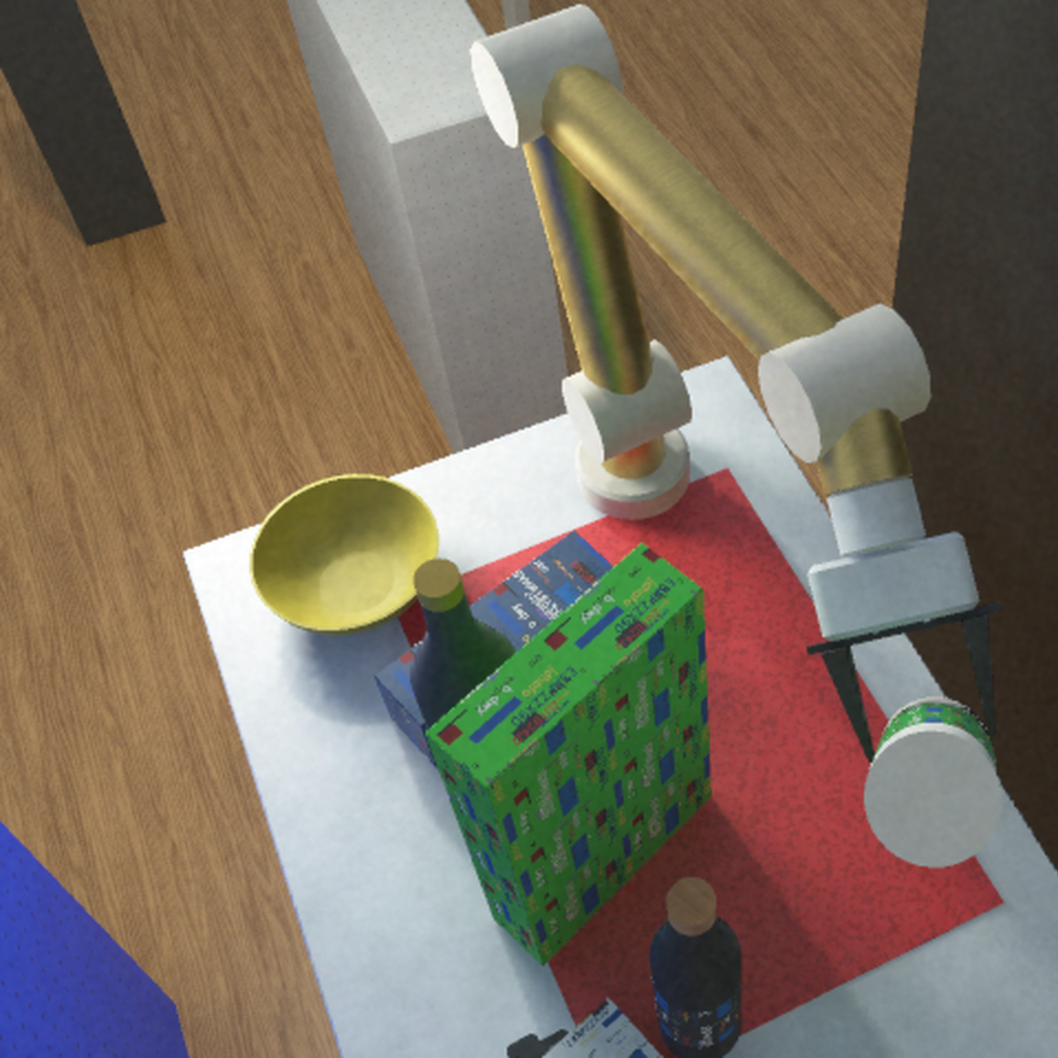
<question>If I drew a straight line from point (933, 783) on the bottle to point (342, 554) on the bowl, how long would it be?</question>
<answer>68cm</answer>
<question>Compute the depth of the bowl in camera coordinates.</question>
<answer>The camera is 132cm from the bowl.</answer>
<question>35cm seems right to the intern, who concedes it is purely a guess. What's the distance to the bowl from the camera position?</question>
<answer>The depth is 132cm.</answer>
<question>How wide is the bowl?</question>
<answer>I'd put it at 16cm.</answer>
